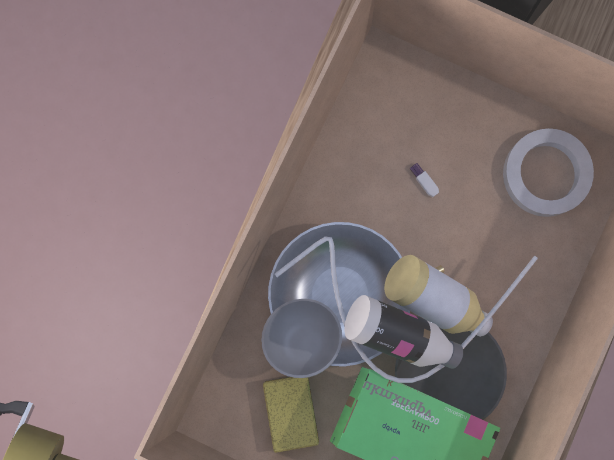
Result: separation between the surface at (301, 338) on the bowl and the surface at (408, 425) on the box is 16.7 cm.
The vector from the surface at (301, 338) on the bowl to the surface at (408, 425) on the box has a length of 16.7 cm.
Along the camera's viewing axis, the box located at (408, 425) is 104.6 cm out.
